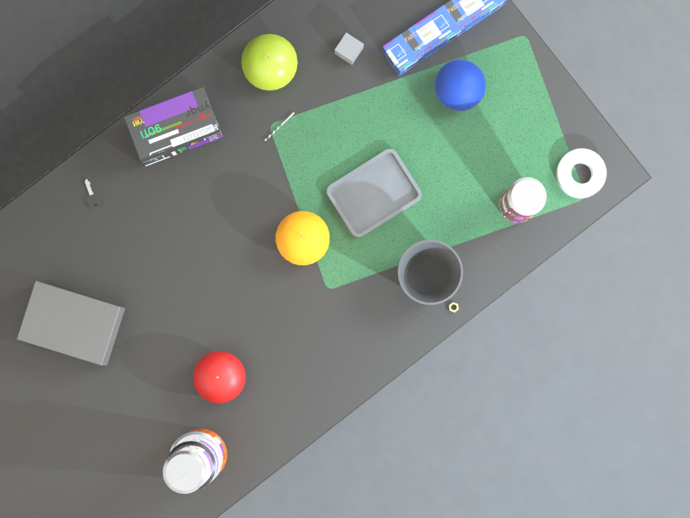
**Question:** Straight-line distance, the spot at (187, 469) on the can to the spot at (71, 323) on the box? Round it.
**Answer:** 0.4 meters

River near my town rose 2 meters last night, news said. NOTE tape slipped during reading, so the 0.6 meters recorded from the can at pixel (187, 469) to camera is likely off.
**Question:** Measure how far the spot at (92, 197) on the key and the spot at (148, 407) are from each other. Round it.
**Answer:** 0.3 meters

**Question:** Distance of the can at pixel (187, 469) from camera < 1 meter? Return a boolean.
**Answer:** false

